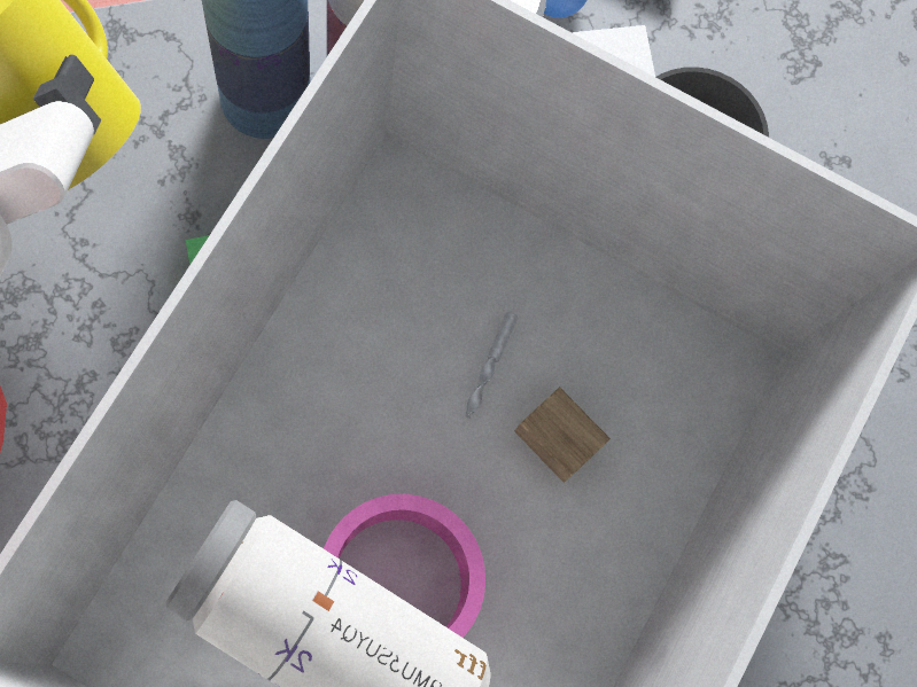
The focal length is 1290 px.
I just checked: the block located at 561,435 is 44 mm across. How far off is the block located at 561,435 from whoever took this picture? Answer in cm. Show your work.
True size ≈ 4.4 cm (your figure)
Edges: (537, 408), (586, 460)
Size in the image = √((586 - 537)² + (460 - 408)²) = 71 px
Depth = focal length · true size / size in the image = 1290 · 4.4 / 71 = 79.9 cm
